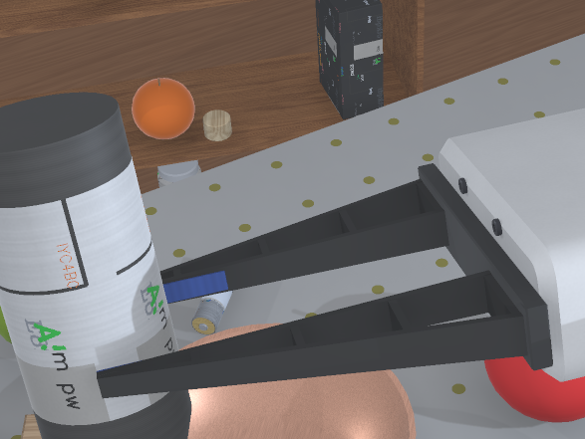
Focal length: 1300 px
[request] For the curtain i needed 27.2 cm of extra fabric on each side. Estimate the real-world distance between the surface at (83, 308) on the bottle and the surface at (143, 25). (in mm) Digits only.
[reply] 2107
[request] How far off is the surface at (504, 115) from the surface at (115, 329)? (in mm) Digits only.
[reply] 531
